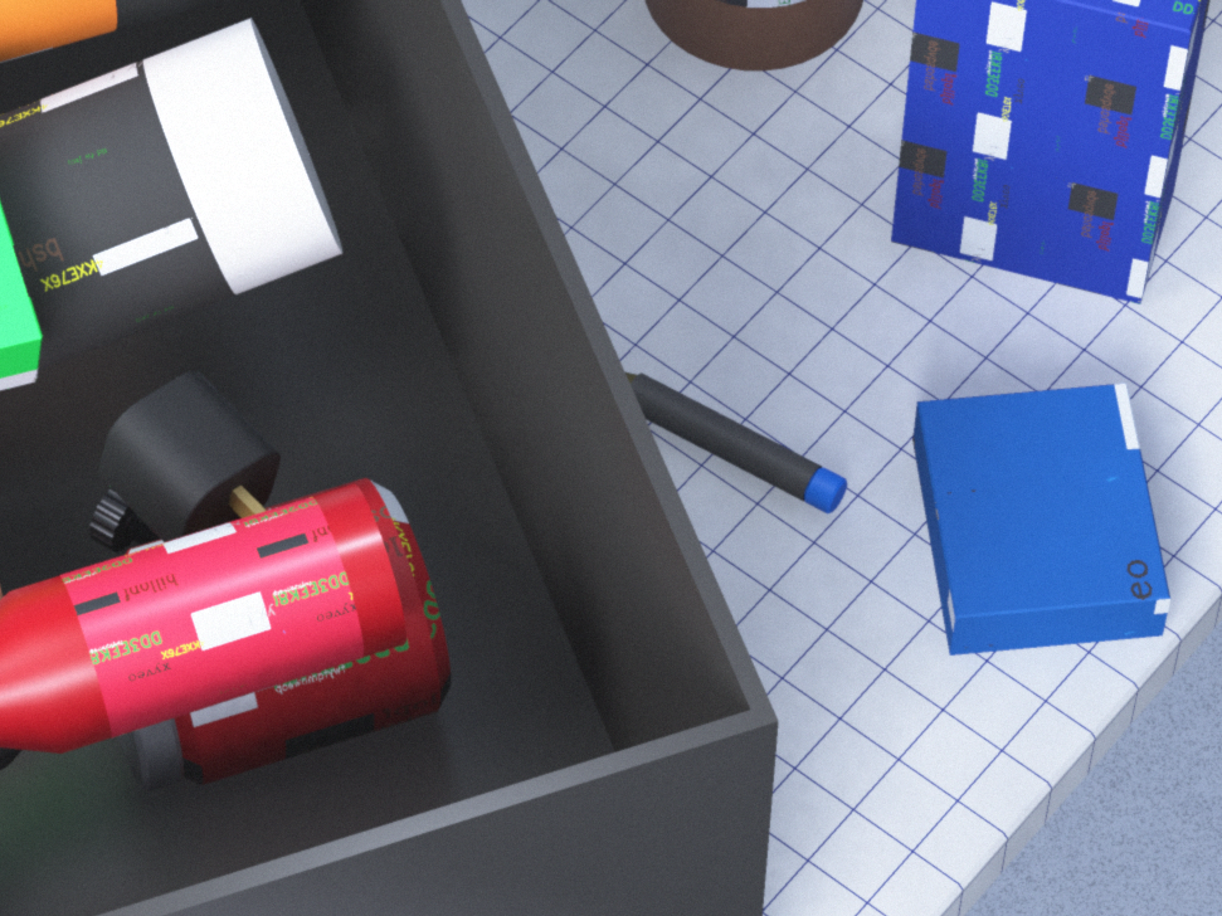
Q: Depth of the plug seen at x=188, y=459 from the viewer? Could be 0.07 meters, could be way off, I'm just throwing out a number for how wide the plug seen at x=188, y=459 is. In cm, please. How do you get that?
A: Real size ≈ 5.3 cm
Opposite edges: (131, 406), (242, 517)
Size in the image = sqrt((242 - 131)^2 + (517 - 406)^2) = 157 px
Focal length ≈ 4830 px
Distance = focal length * real size / size in the image = 4830 * 5.3 / 157 = 163.1 cm
